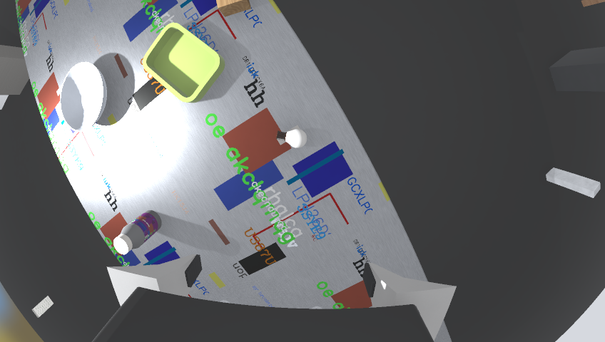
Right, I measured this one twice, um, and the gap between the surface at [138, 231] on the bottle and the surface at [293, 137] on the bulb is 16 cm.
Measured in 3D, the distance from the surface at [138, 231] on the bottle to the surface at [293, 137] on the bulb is 16 cm.
